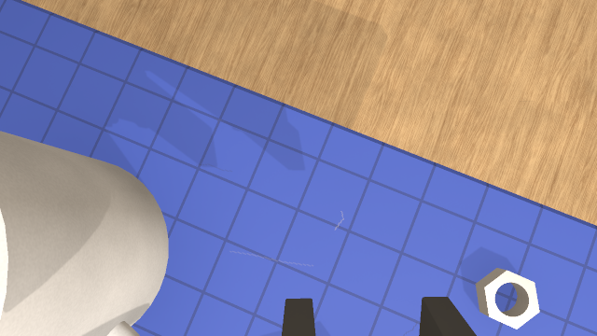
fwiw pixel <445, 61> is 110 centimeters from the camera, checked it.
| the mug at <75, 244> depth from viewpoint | 14.5 centimeters |
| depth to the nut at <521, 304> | 21.6 centimeters |
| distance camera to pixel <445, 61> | 110 centimeters |
